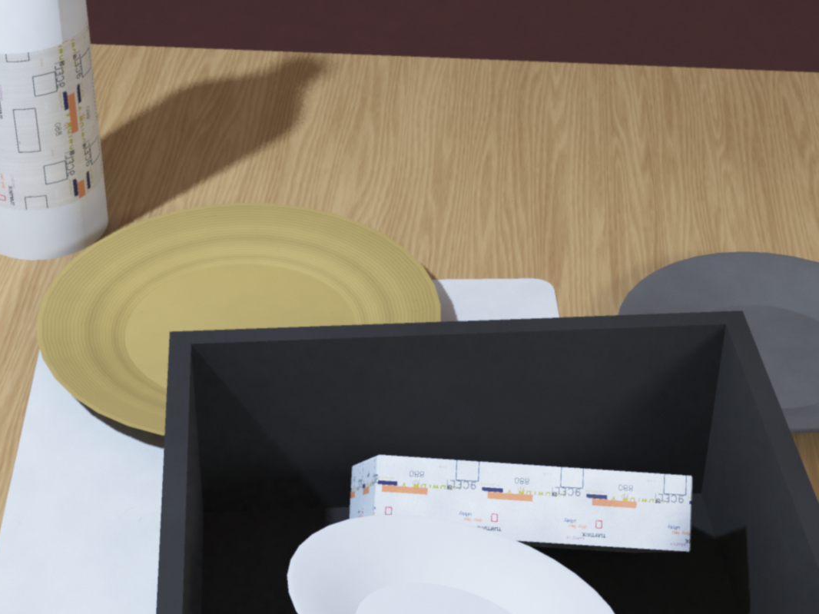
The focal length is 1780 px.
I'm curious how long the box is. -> about 17.1 cm
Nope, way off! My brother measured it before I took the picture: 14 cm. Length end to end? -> 14 cm
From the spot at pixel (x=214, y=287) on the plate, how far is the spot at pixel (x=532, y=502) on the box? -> about 29.6 cm
